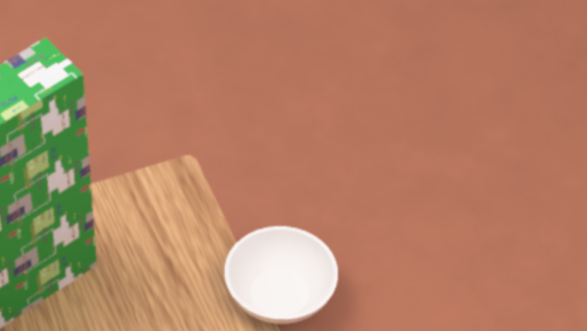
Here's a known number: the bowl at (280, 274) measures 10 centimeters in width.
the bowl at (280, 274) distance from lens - 182 centimeters
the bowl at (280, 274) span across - 10 centimeters
